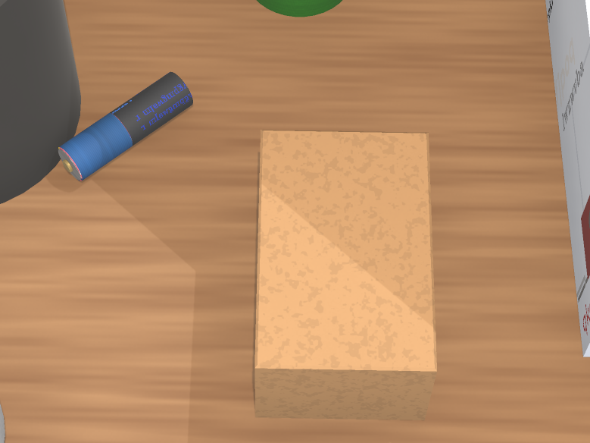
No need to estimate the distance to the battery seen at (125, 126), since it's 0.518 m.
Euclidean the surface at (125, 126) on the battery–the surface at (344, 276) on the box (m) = 0.104
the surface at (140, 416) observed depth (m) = 0.484
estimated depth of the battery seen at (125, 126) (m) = 0.518
